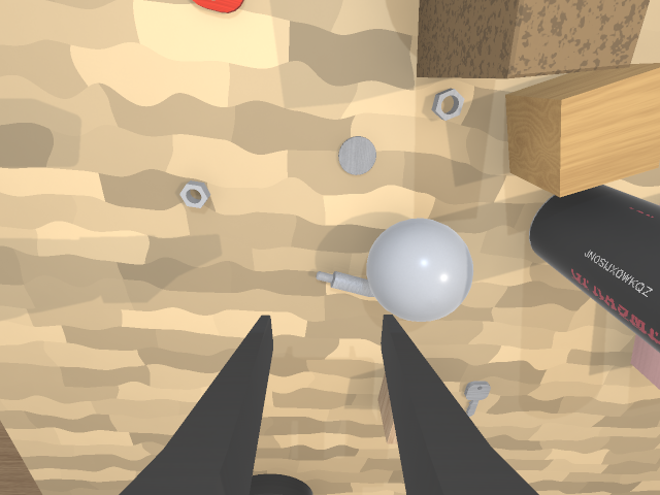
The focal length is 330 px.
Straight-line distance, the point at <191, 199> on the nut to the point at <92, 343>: 14.1 centimeters.
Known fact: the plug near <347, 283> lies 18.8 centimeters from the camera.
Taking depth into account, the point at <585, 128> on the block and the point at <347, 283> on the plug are 12.7 centimeters apart.
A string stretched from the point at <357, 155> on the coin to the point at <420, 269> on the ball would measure 6.4 centimeters.
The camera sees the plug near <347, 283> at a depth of 18.8 centimeters.
